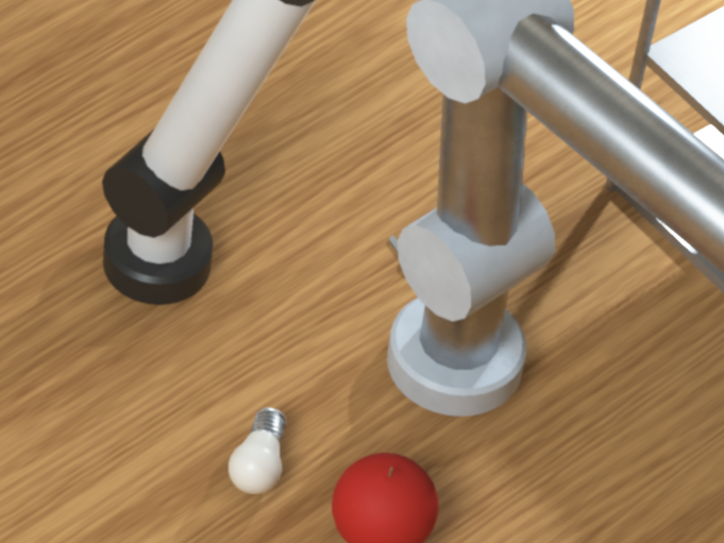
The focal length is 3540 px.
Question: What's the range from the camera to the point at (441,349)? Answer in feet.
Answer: 9.5 ft

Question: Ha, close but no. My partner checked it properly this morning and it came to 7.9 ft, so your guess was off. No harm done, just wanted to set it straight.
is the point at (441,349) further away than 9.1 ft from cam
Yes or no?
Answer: No

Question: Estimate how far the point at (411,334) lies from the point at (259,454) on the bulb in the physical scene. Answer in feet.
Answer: 0.5 ft

